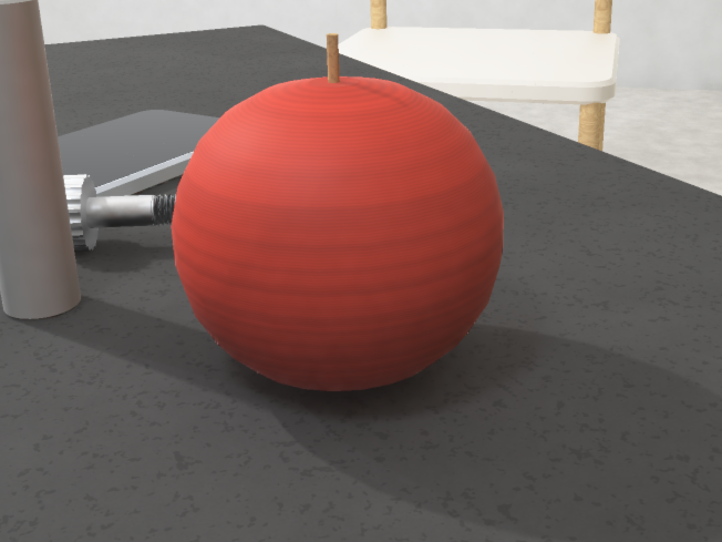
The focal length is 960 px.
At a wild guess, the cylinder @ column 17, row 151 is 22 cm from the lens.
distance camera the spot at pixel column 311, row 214 18 cm
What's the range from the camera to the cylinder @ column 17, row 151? 24 cm
